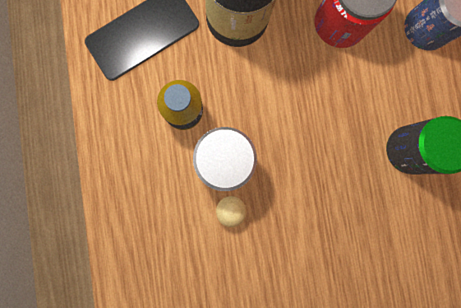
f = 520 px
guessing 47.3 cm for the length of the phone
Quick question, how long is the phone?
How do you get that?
Depth ≈ 72.3 cm
Endpoints: (95, 61), (187, 4)
Apparent span = √((187 − 95)² + (61 − 4)²) = 108 px
Physical span = depth × apparent span ÷ focal length = 72.3 × 108 ÷ 520 = 15.0 cm
